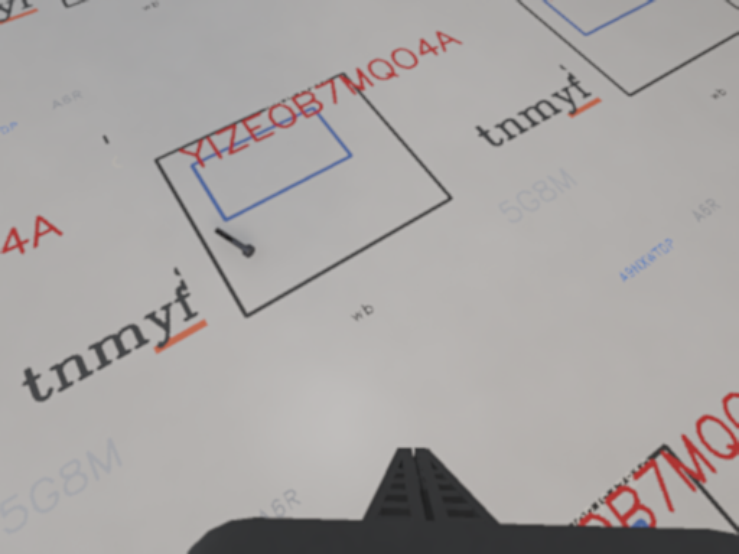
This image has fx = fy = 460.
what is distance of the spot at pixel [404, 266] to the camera Seen from the camera, the spot at pixel [404, 266] lies at a depth of 25.5 cm.
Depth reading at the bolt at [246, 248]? Relative to the camera, the bolt at [246, 248] sits at a depth of 25 cm.
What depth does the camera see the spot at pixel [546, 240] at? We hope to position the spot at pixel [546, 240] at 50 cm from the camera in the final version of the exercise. In camera coordinates, the spot at pixel [546, 240] has a depth of 26.3 cm.
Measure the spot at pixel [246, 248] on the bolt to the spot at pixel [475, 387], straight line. Going straight from the spot at pixel [246, 248] on the bolt to the spot at pixel [475, 387] covers 14.1 cm.
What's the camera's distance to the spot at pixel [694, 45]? The distance from the camera to the spot at pixel [694, 45] is 33.1 cm.
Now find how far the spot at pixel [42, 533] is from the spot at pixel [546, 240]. Straight-line distance, the spot at pixel [546, 240] to the spot at pixel [42, 533]: 28.5 cm.
